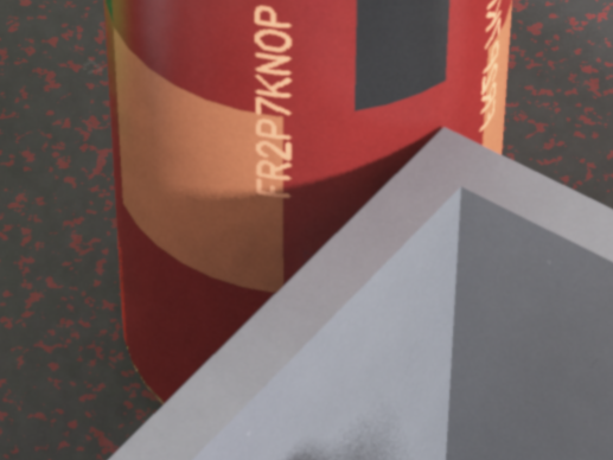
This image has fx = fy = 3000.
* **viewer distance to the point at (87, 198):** 0.57 m
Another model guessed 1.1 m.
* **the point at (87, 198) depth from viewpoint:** 0.57 m
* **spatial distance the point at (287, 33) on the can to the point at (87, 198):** 0.13 m
